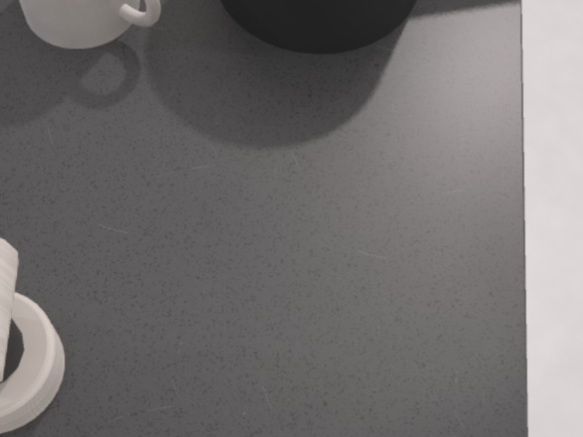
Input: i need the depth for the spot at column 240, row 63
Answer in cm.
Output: 67.9
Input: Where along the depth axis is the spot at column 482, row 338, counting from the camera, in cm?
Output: 57.5
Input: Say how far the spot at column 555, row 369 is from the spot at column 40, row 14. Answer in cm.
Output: 104.7
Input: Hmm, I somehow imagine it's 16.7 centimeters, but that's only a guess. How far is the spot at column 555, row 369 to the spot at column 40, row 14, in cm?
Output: 104.7
